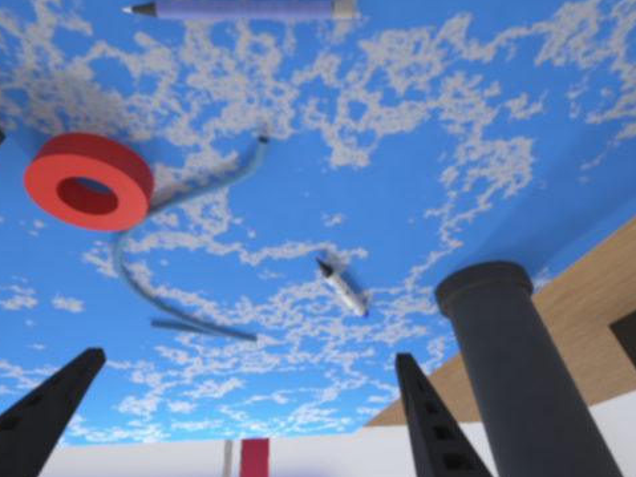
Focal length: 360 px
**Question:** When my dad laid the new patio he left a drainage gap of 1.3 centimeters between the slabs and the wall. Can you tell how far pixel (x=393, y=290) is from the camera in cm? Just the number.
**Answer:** 36

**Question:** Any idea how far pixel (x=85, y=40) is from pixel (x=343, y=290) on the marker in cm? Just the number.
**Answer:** 25.6

